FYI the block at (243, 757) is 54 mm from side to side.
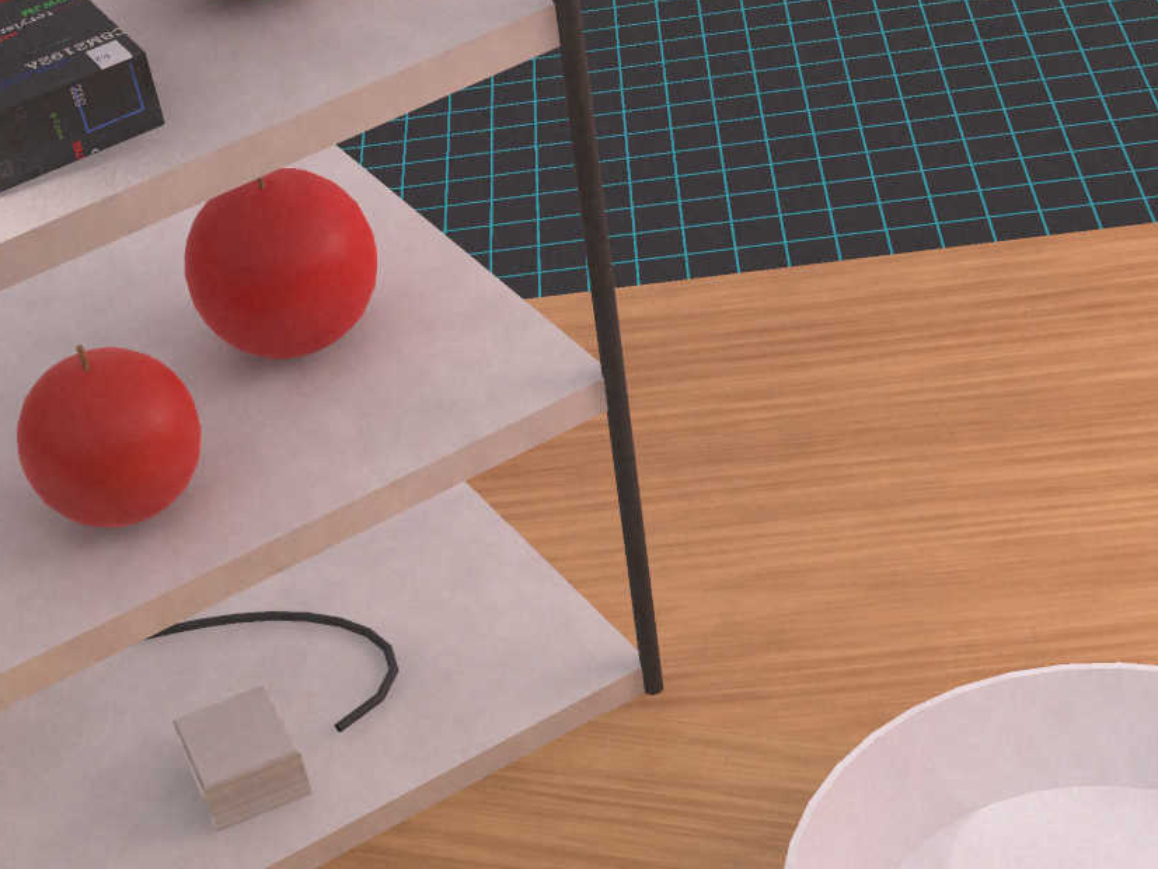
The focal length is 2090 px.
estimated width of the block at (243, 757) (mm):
54
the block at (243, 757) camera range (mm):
1076
